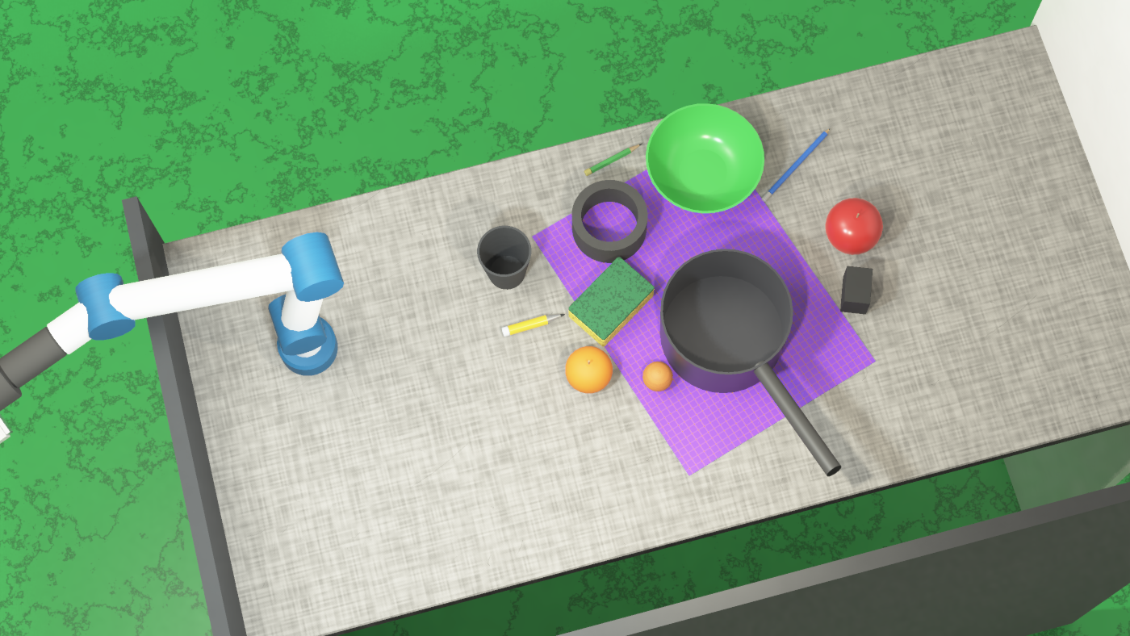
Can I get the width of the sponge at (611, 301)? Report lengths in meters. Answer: 0.07 meters
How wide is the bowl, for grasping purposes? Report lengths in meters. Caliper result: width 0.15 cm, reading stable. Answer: About 0.15 meters, going by the photo. Is 0.15 cm a typo?
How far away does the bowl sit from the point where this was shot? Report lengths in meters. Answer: 2.68 meters
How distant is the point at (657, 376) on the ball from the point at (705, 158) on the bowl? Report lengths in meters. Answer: 0.33 meters
